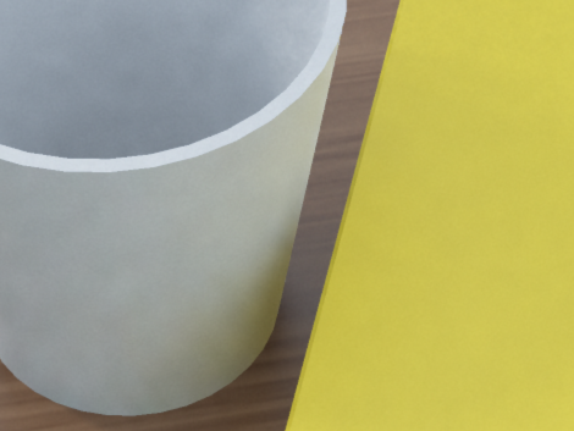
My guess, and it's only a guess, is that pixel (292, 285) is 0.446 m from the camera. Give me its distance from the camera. I'd say 0.536 m.
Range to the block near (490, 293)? About 0.475 m.
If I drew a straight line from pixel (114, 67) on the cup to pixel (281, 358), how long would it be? ~0.068 m
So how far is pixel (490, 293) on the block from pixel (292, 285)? They're about 0.071 m apart.
